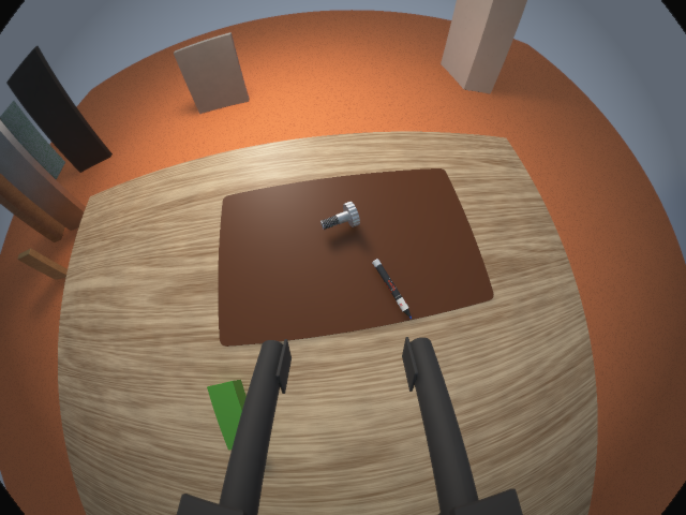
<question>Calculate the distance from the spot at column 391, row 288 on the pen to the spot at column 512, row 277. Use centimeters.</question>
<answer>Approximately 22.2 centimeters</answer>
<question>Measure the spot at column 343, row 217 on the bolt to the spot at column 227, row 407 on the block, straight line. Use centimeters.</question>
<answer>Approximately 31.1 centimeters</answer>
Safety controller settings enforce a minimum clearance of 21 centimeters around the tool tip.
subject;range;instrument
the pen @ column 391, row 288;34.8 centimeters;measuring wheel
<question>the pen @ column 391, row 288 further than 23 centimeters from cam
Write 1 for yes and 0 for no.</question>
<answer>1</answer>
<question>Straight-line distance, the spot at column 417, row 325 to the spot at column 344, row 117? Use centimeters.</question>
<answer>Approximately 144.4 centimeters</answer>
